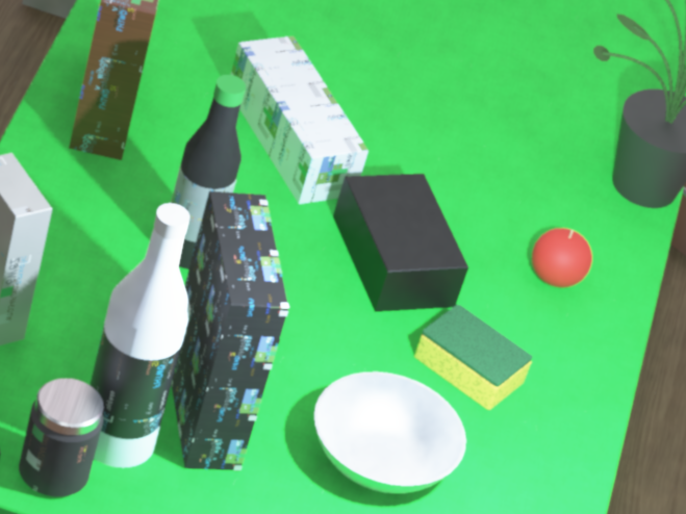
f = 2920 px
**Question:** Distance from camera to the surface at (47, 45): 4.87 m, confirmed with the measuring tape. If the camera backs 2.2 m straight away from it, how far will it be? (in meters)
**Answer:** 7.07 m

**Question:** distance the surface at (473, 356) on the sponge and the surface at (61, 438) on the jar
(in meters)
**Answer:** 0.54 m

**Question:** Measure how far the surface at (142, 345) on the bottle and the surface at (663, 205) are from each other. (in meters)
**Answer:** 0.9 m

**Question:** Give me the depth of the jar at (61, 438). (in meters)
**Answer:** 2.99 m

